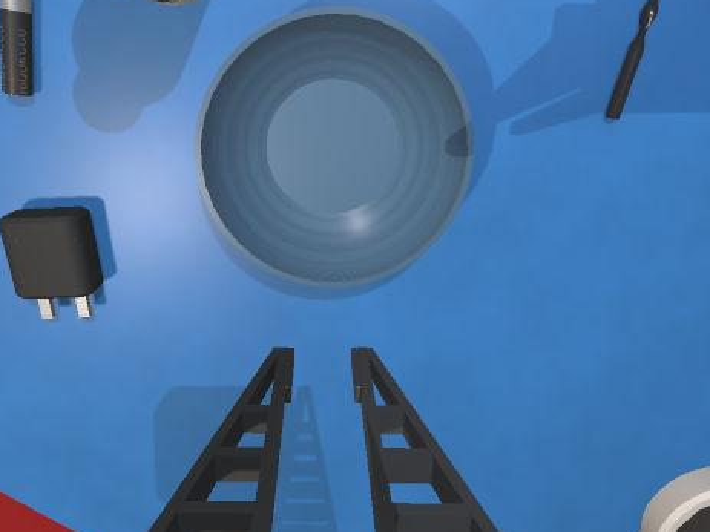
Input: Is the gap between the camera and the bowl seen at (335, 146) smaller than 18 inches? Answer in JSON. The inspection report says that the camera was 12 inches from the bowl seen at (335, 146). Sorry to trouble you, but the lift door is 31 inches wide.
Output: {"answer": true}
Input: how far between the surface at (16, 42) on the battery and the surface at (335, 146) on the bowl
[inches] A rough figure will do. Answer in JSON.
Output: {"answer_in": 7}
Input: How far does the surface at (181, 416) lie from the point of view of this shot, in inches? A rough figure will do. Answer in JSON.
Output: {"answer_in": 15}
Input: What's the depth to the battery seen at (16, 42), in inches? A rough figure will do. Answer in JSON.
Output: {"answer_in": 11}
